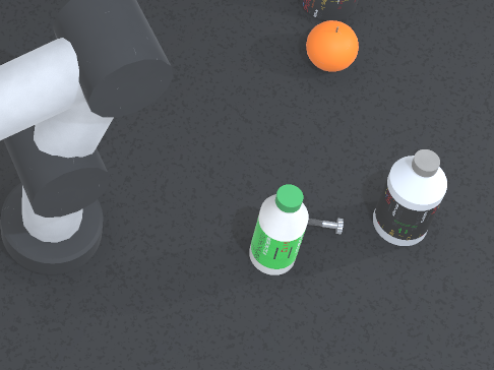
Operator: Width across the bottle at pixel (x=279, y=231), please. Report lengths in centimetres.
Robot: 5cm
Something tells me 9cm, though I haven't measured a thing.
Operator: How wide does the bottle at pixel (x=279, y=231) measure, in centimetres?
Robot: 5cm
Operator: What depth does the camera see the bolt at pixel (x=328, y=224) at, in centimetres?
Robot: 171cm
